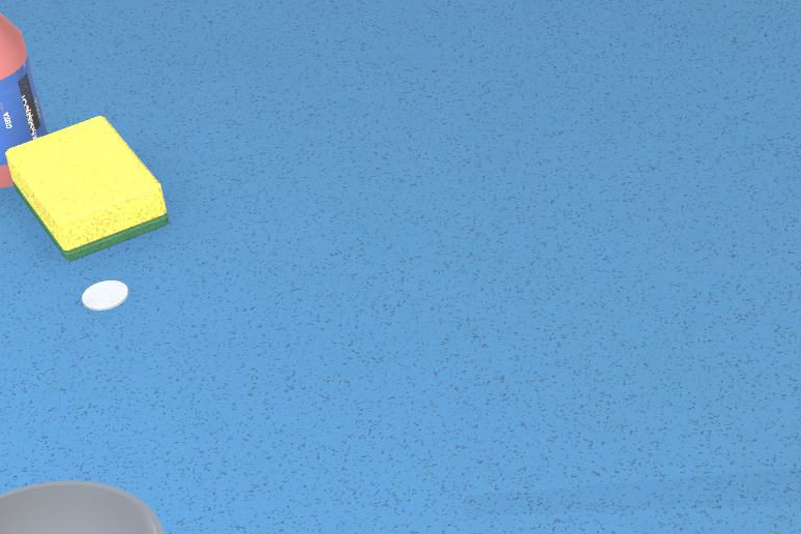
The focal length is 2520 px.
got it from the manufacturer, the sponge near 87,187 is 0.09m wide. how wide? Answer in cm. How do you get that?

True span ≈ 9.0 cm (as stated)
So the width is 9.0 cm.
